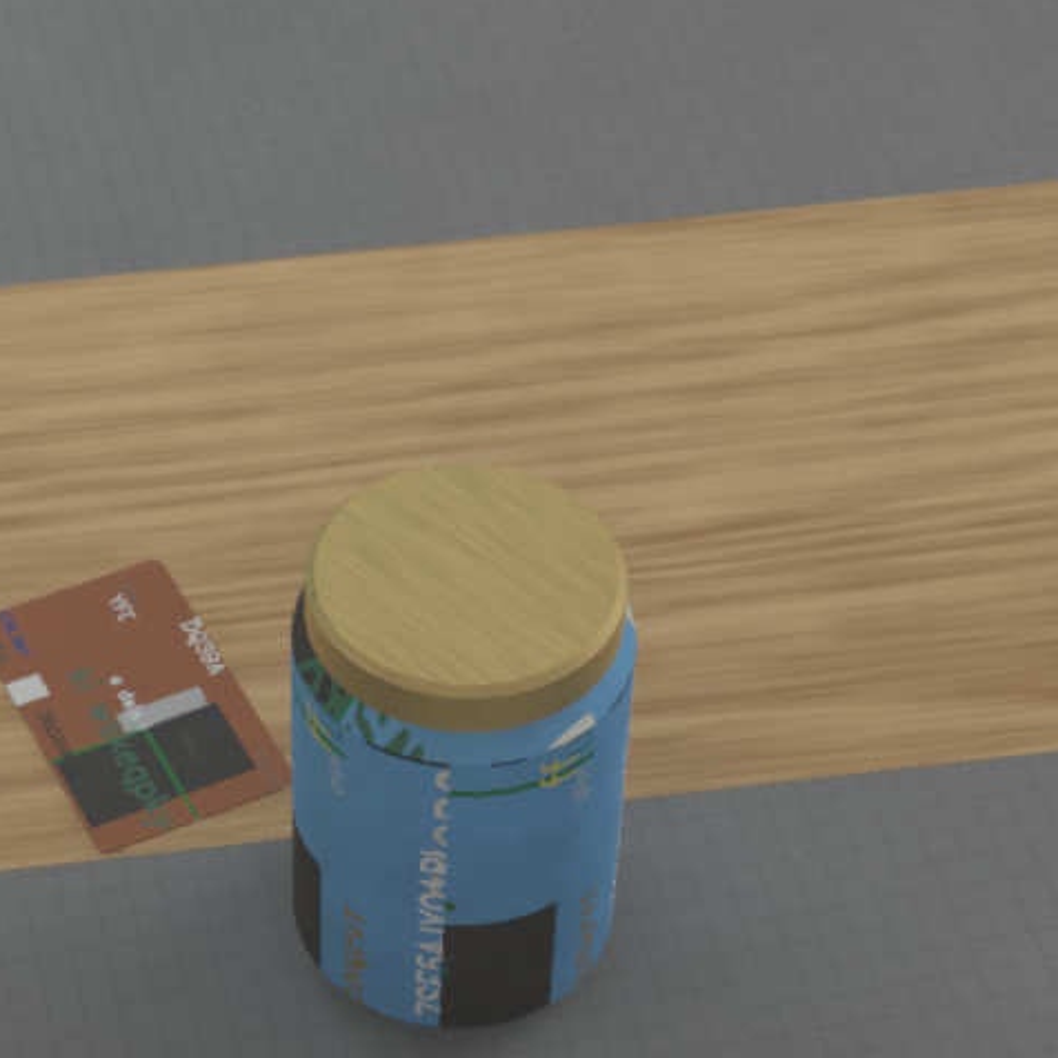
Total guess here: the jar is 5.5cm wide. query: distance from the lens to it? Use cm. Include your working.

True span ≈ 7.4 cm
Endpoints: (292, 745), (625, 745)
Span in the image = 625 - 292 = 333 px
Focal length ≈ 3710 px
Distance from the camera = focal length * true span / span in the image = 3710 * 7.4 / 333 = 82.4 cm
